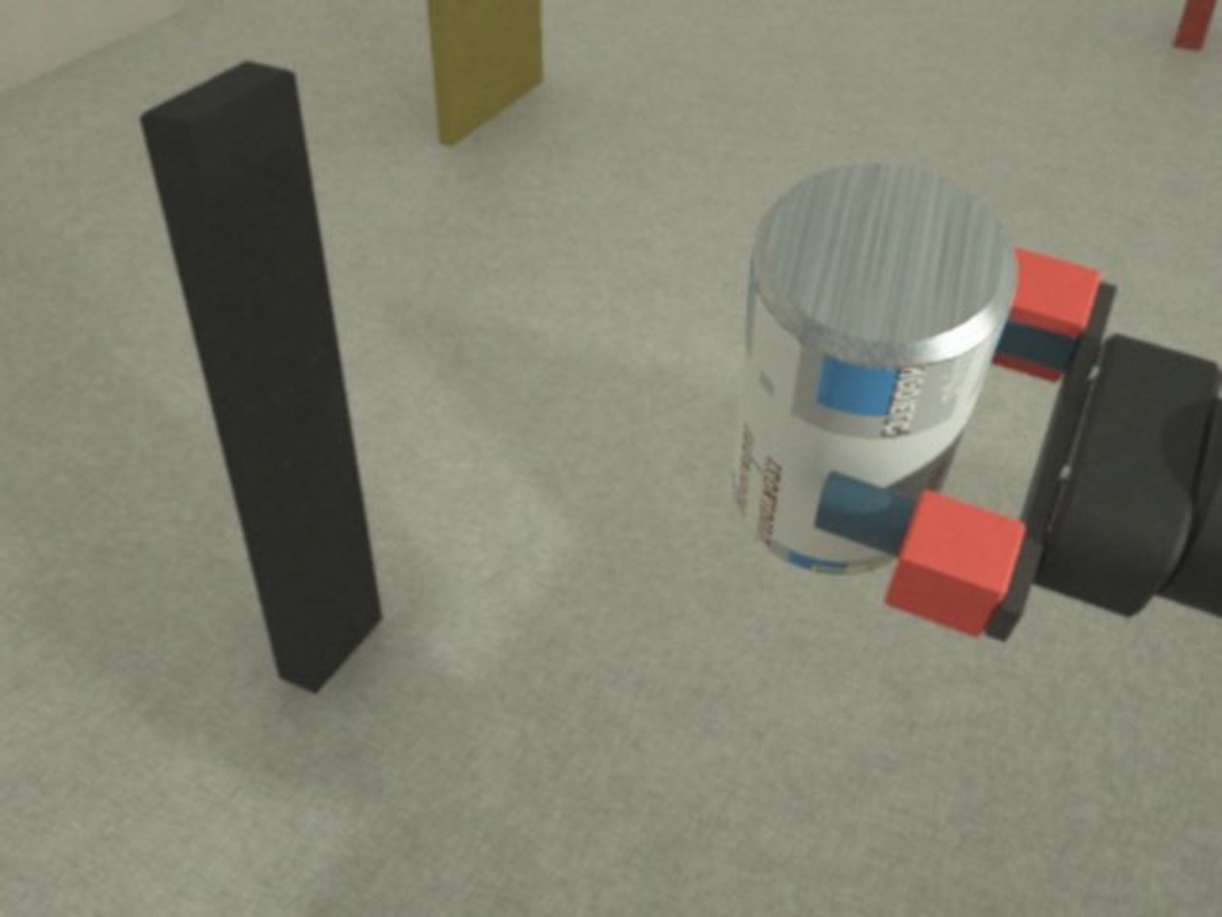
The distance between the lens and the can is 28.9 cm.
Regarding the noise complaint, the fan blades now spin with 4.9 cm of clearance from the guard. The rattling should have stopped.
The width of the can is 6.4 cm.
